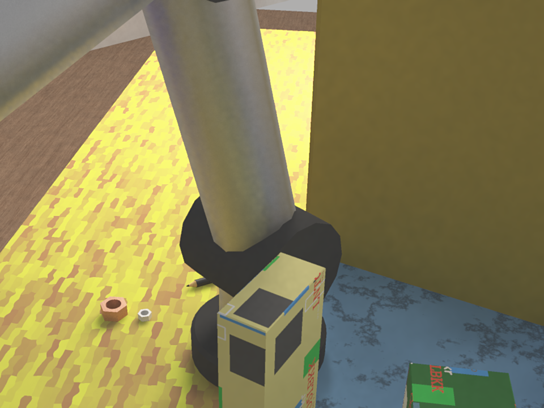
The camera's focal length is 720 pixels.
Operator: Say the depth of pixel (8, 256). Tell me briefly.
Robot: Roughly 34.4 inches from the viewpoint.
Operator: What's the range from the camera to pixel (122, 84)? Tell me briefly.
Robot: Maybe 153.6 inches.
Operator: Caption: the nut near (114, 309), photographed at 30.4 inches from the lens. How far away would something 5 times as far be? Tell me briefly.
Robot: That comes to 152 inches.
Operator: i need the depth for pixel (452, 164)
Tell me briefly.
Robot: 29.6 inches.
